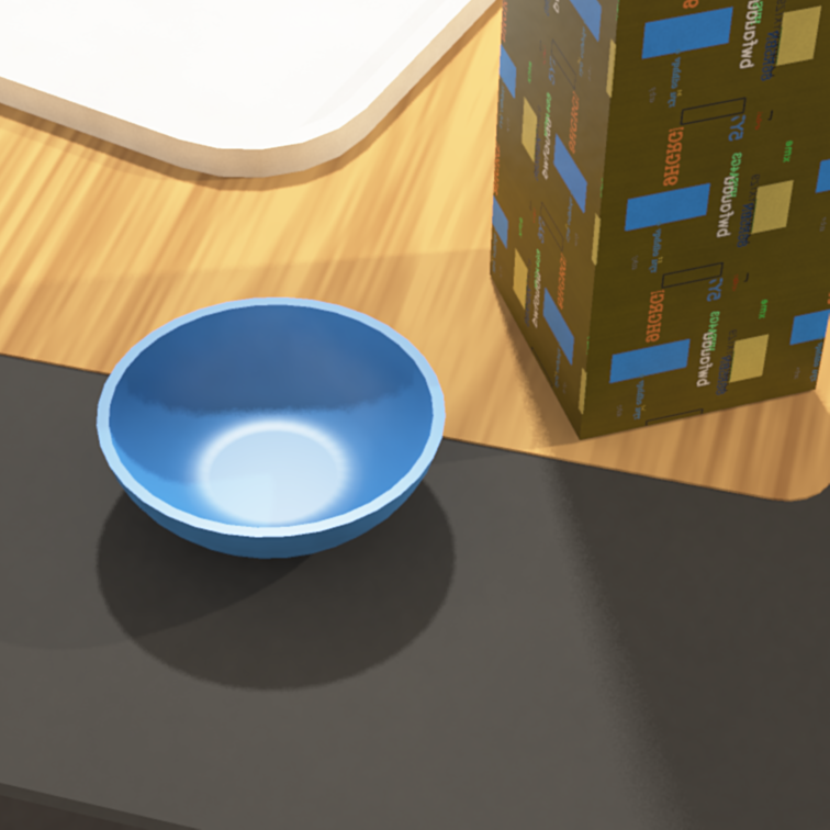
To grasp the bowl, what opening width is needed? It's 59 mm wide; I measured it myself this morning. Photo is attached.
59 mm.
